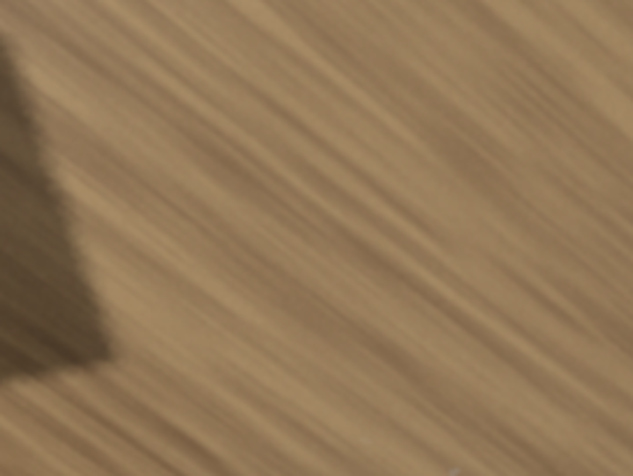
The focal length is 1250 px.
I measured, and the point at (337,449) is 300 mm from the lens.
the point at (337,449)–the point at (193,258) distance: 60 mm
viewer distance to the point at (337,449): 300 mm
